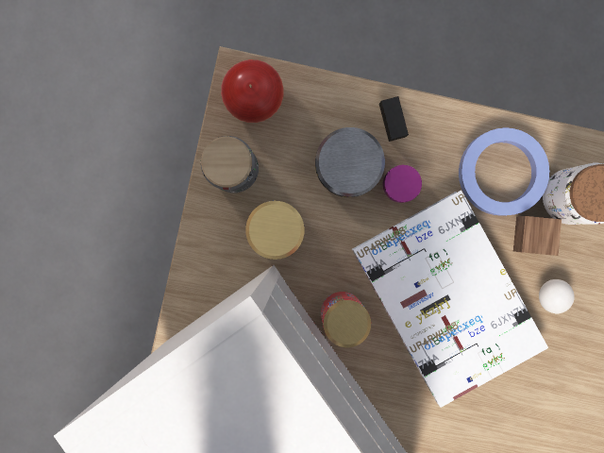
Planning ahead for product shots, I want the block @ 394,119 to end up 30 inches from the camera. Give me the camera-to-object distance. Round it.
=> 42 inches
